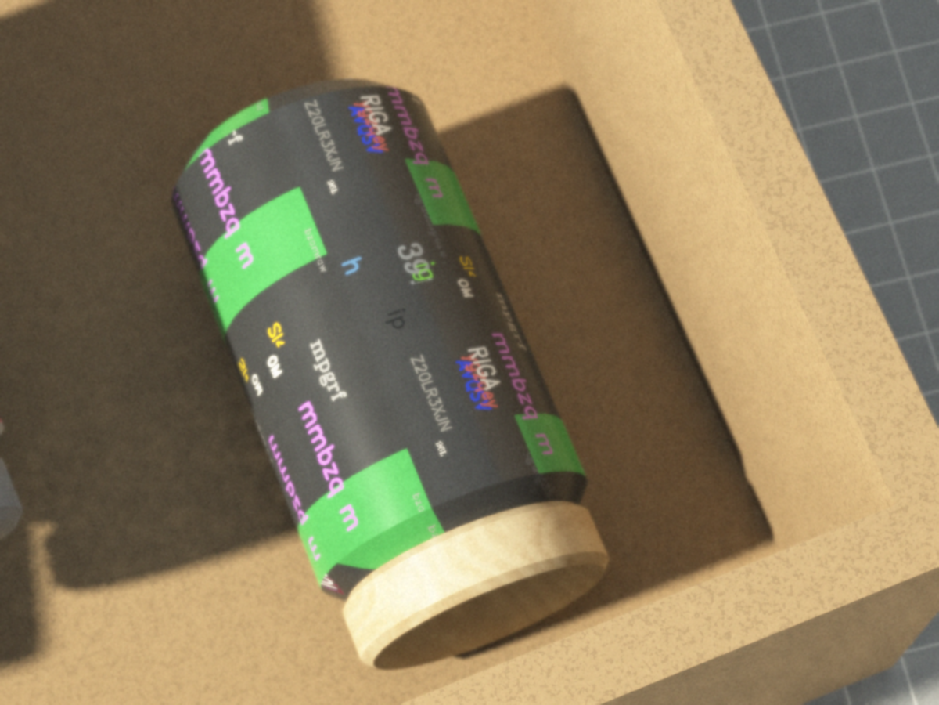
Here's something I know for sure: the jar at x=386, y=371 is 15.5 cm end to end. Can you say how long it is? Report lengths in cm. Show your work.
Actual size = 15.5 cm (given)
Answer: 15.5 cm
